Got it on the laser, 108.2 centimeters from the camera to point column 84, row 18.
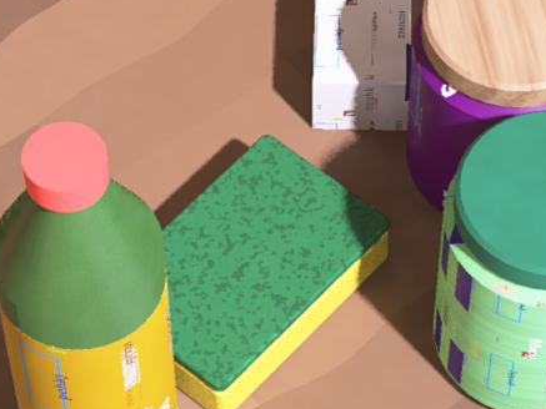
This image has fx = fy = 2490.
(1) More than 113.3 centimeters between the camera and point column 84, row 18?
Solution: No
